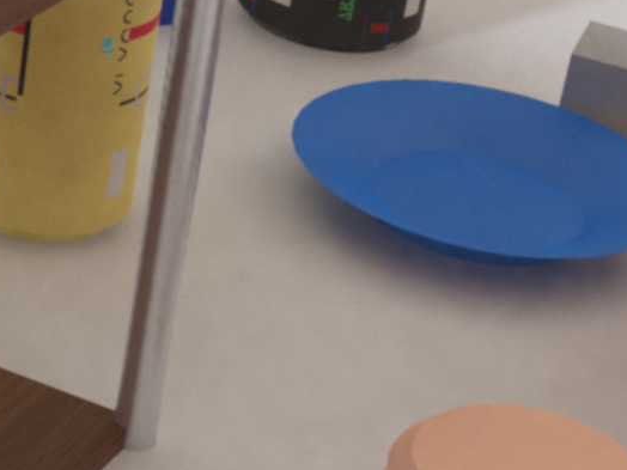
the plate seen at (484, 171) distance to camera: 840 millimetres
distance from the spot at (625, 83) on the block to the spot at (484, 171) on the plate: 67 millimetres
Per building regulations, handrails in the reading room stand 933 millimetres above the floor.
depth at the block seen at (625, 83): 858 millimetres
